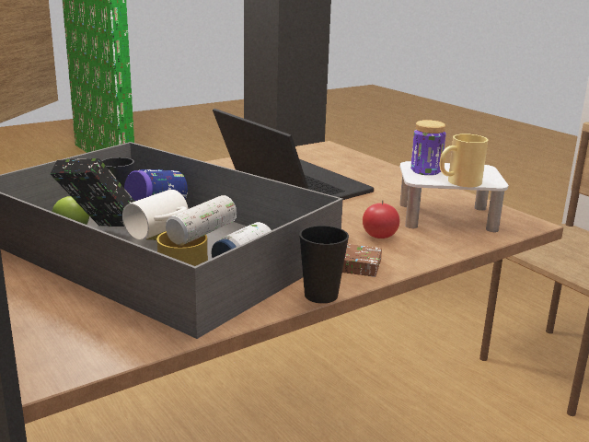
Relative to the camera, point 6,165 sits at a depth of 4.604 metres.
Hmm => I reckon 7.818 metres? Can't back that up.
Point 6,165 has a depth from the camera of 4.604 metres.
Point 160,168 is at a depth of 1.609 metres.
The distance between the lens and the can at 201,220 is 1.204 metres.
